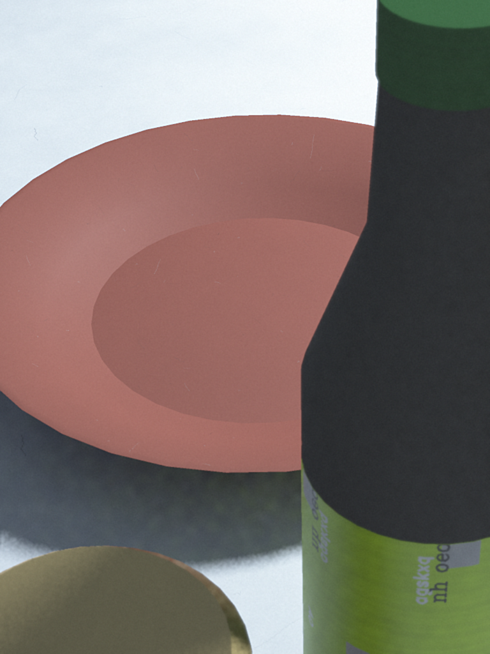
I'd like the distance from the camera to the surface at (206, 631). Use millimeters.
315 mm
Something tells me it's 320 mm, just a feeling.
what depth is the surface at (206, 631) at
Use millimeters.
315 mm
